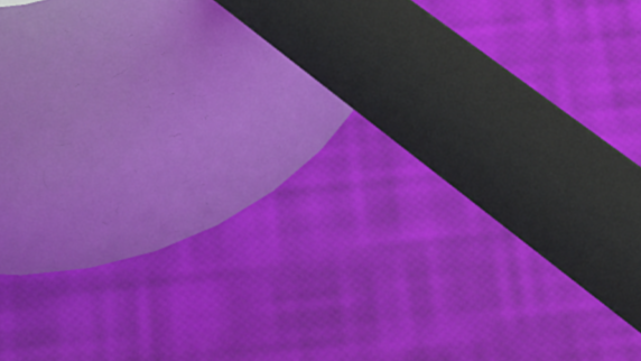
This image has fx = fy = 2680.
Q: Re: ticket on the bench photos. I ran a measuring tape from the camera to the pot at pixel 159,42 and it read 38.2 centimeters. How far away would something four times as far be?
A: 152.8 centimeters
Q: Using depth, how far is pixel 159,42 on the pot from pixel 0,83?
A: ~2.3 centimeters
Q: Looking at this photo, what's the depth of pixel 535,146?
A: ~33.4 centimeters
